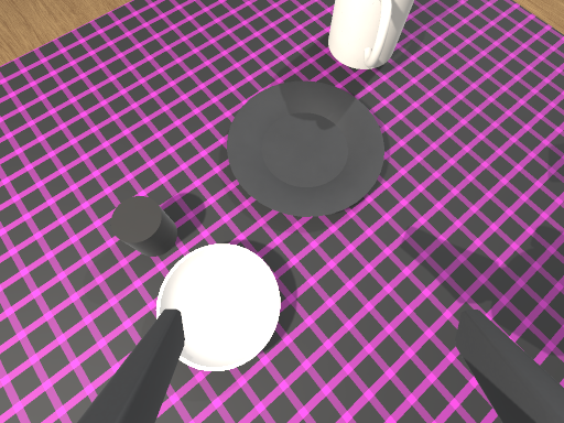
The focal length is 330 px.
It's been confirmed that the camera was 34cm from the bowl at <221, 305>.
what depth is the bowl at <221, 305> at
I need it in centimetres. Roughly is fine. 34cm.
